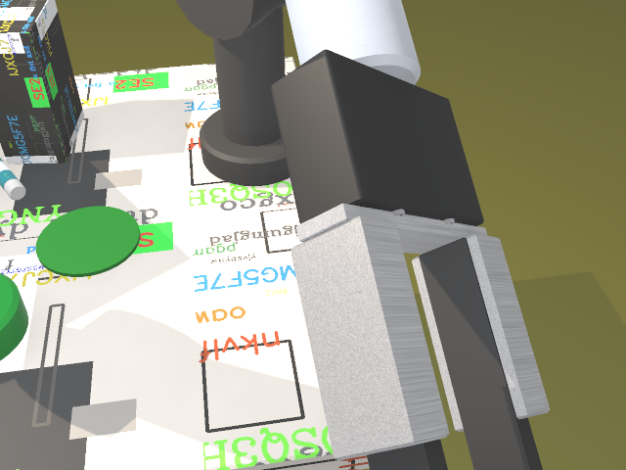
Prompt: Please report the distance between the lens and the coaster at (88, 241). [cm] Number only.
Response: 67.7

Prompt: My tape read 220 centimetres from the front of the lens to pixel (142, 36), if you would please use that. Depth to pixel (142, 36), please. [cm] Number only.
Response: 220

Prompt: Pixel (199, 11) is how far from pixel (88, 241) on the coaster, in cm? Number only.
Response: 21.7

